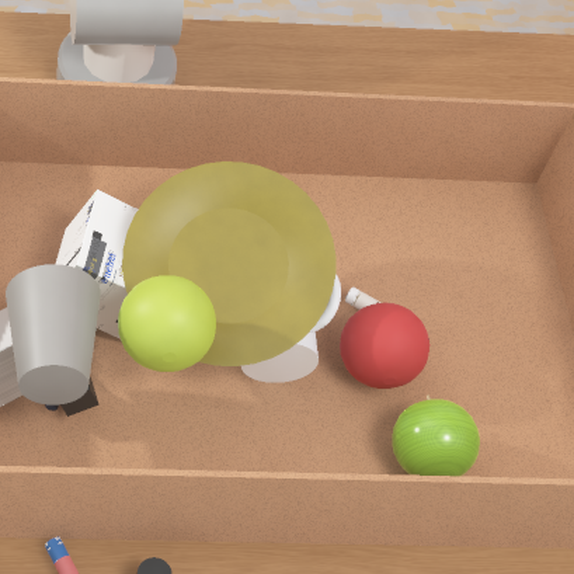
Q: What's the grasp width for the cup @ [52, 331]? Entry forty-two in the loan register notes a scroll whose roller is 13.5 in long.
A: 2.7 in.
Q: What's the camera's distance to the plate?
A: 47.2 in.
